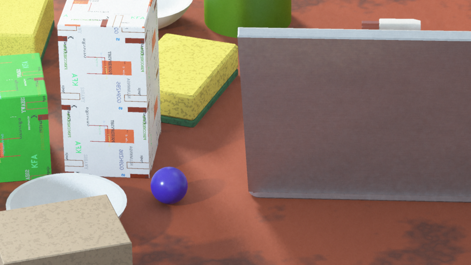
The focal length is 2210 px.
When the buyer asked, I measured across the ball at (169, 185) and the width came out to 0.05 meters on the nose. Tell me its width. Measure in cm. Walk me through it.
Actual span = 5.0 cm (your figure)
So the width is 5.0 cm.
